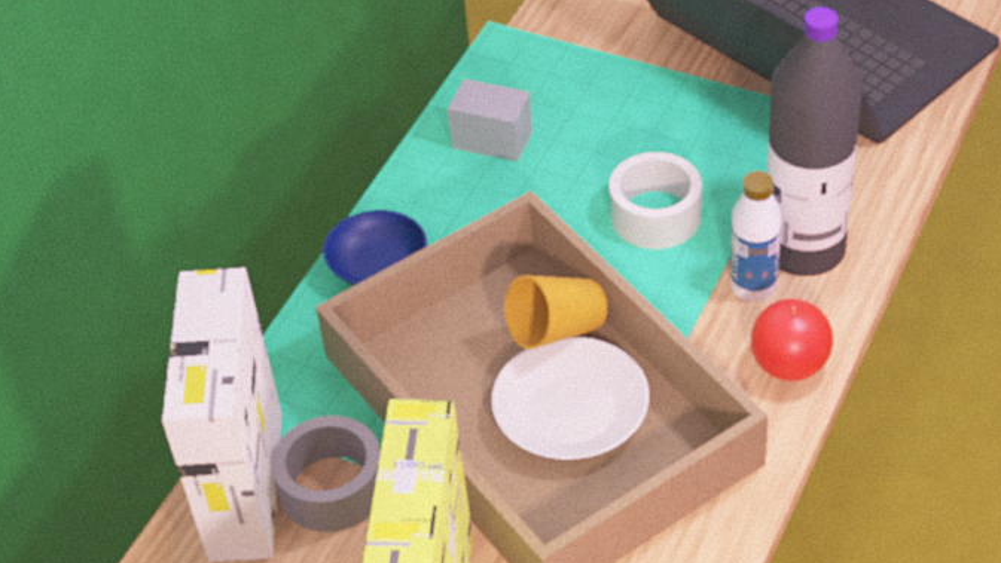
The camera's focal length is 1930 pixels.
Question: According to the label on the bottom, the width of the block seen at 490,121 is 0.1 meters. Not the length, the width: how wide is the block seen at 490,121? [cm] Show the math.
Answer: Physical size = 10.0 cm, as given
No estimate is needed, so the answer is 10.0 cm.
